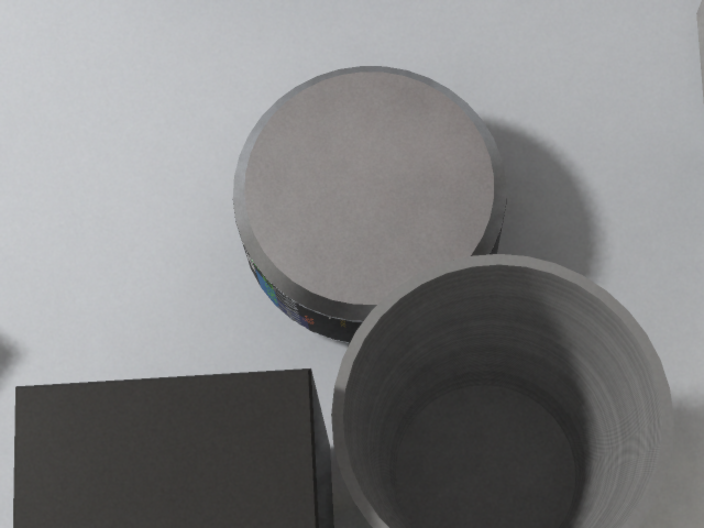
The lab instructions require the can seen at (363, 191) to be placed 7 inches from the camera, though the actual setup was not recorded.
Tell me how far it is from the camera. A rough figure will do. 18 inches
